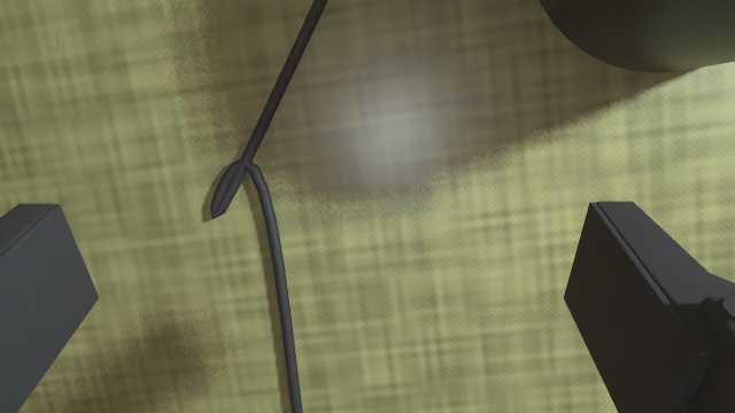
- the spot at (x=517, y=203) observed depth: 0.167m
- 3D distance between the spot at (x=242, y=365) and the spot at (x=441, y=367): 0.077m
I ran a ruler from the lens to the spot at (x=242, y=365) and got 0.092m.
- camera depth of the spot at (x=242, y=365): 0.092m
